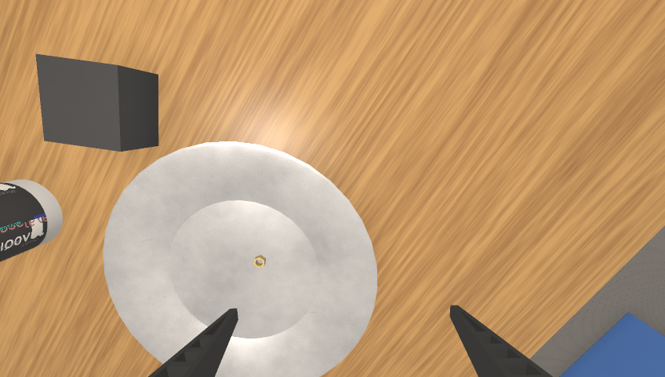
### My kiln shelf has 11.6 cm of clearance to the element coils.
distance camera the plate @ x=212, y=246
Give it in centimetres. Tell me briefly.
About 27.6 cm.

